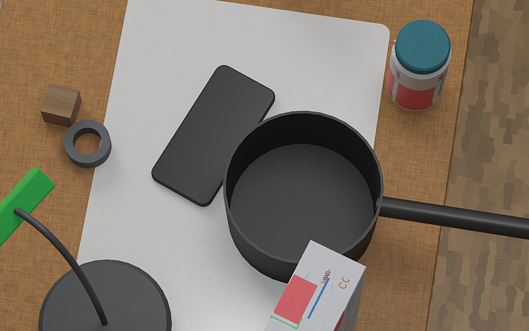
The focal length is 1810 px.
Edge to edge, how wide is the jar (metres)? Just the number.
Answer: 0.06
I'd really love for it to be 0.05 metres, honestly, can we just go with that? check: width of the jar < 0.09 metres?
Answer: yes
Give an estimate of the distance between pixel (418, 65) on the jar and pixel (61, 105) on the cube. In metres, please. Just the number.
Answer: 0.4
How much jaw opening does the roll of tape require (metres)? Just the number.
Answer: 0.05
